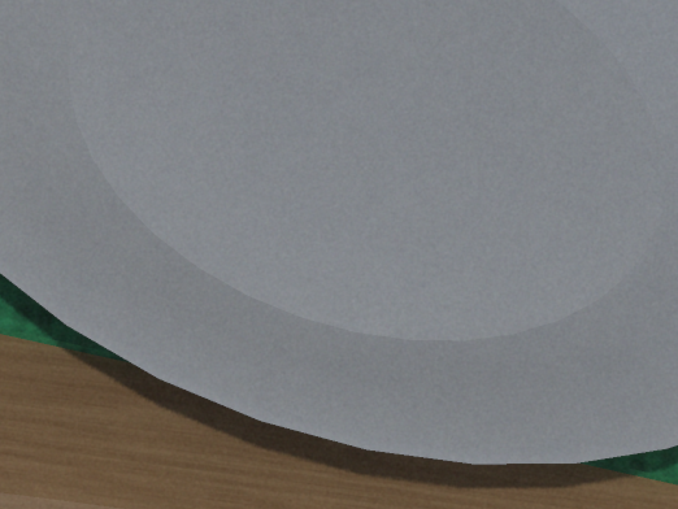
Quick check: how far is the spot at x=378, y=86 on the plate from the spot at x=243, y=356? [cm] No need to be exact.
10 cm
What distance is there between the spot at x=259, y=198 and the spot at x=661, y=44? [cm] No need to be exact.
11 cm
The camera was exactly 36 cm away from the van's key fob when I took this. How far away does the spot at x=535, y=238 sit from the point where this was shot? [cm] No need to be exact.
59 cm
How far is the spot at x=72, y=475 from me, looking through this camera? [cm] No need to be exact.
53 cm
